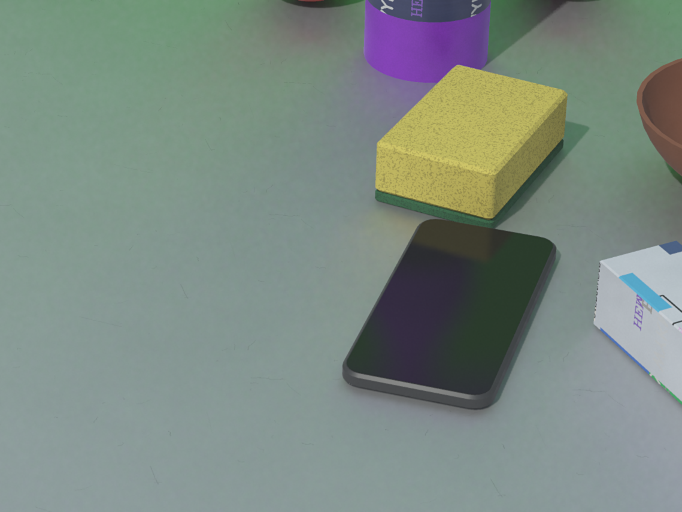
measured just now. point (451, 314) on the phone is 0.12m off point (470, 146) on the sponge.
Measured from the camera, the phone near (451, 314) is 1.1m away.
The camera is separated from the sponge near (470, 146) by 1.185m.
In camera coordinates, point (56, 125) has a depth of 1.266m.
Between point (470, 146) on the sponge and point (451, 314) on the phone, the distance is 0.12m.
